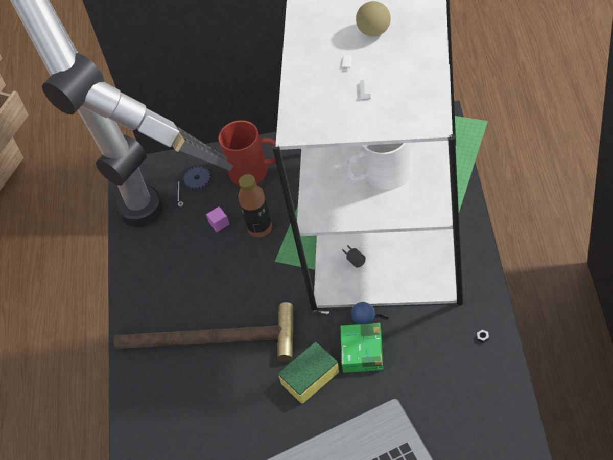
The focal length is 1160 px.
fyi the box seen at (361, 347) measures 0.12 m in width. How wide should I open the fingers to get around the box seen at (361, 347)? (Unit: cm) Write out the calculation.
True size ≈ 12.0 cm (given)
So the width is 12.0 cm.
